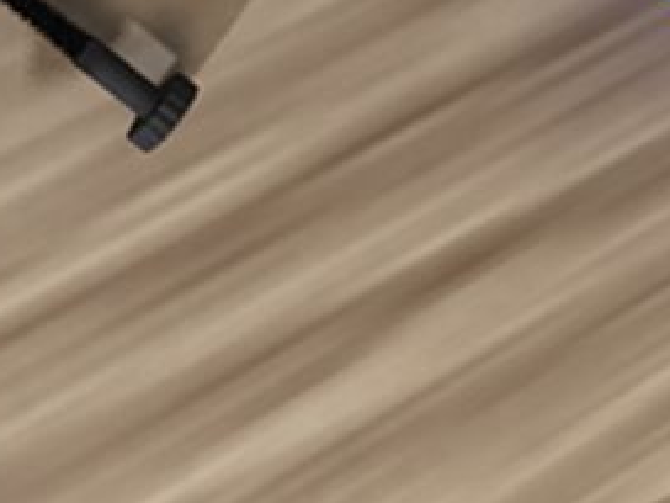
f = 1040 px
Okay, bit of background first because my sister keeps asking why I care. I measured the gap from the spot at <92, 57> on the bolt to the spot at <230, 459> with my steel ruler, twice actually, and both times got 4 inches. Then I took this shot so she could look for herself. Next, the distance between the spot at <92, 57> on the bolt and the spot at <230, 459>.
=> 4 inches.
